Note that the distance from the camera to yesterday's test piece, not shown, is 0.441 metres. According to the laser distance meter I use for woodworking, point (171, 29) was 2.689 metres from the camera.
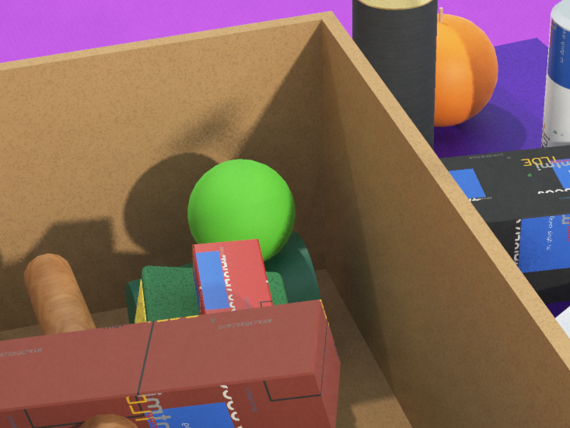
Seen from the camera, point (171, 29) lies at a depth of 2.689 metres.
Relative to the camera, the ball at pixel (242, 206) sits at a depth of 0.797 metres.
